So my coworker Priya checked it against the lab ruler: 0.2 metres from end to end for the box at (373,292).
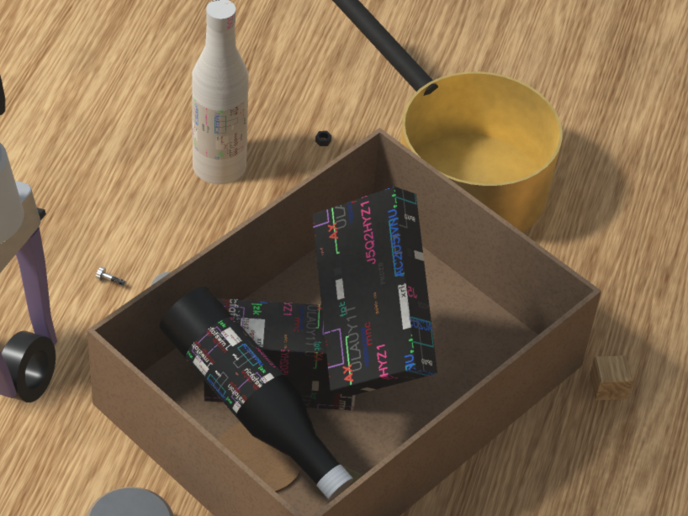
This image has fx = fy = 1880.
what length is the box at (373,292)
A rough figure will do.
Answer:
It's 0.2 metres, as stated.
